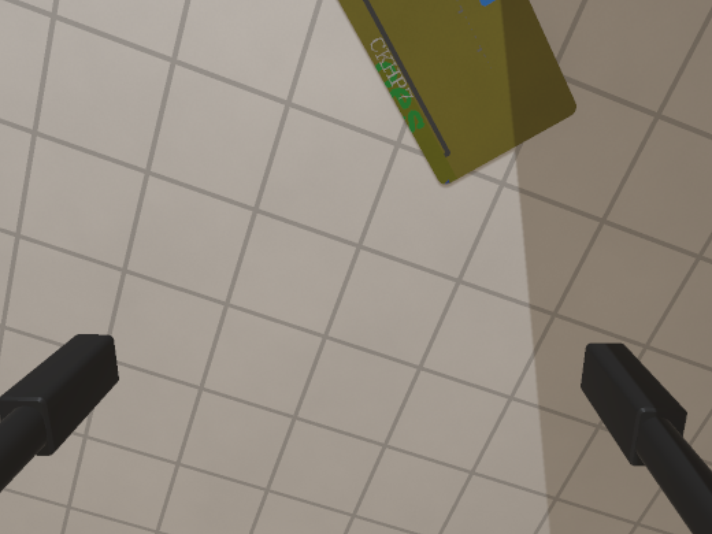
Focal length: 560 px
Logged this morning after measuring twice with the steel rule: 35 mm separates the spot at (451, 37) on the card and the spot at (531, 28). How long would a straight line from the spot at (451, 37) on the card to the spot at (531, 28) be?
Going straight from the spot at (451, 37) on the card to the spot at (531, 28) covers 35 mm.
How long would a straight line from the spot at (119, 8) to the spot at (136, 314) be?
In the real scene, the spot at (119, 8) and the spot at (136, 314) are separated by 146 mm, point to point.
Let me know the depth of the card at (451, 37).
The card at (451, 37) is at a depth of 239 mm.
